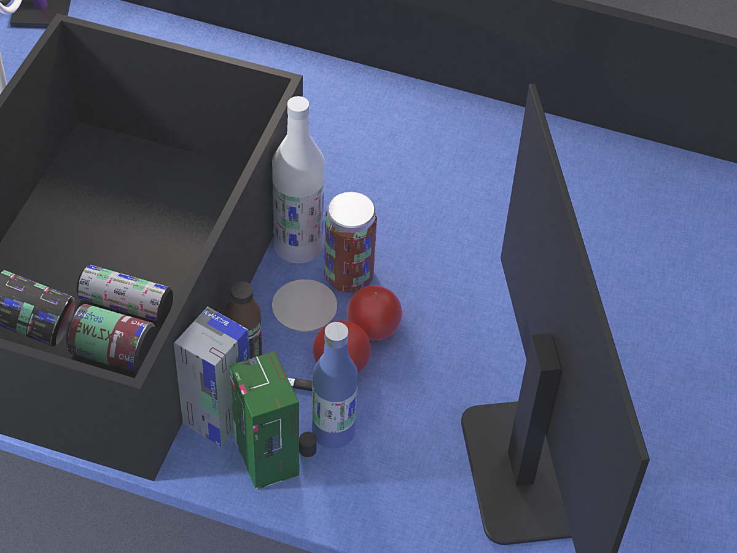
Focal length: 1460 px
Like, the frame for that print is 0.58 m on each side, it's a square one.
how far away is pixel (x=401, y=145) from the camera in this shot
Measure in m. 2.4 m
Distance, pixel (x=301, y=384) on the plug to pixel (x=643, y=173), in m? 0.7 m
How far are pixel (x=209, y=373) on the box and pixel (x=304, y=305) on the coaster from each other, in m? 0.31 m
